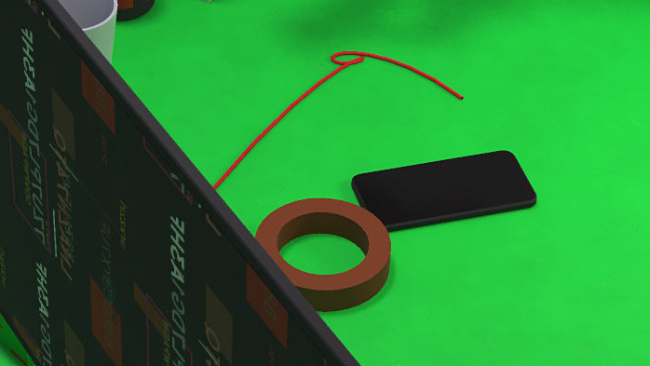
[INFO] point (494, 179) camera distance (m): 1.9
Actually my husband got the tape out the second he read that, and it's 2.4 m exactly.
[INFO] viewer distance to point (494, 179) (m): 2.4
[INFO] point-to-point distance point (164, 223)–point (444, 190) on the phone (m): 0.9
